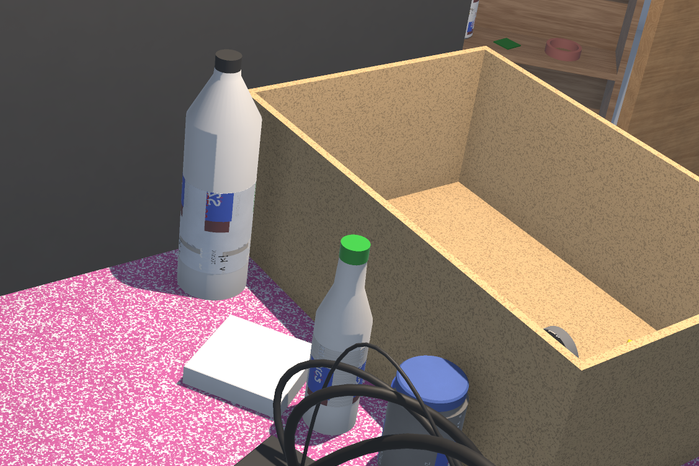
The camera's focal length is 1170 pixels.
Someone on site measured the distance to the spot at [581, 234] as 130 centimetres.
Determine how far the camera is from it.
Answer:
130 centimetres
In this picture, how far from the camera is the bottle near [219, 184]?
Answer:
111.7 centimetres
